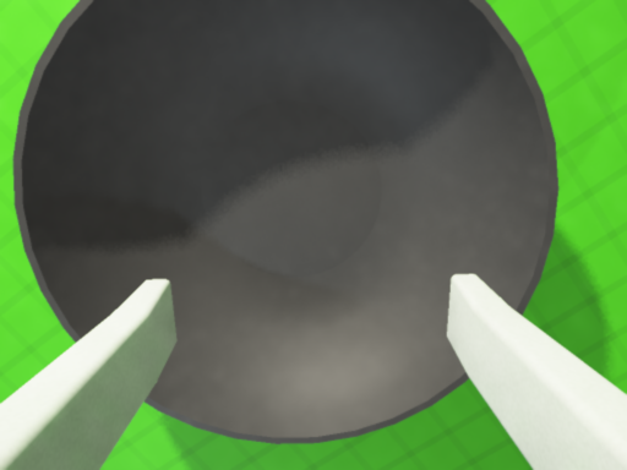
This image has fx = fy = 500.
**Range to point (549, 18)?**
0.197 m.

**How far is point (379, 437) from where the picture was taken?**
0.256 m.

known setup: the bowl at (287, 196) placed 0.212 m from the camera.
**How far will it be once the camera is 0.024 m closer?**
0.188 m.

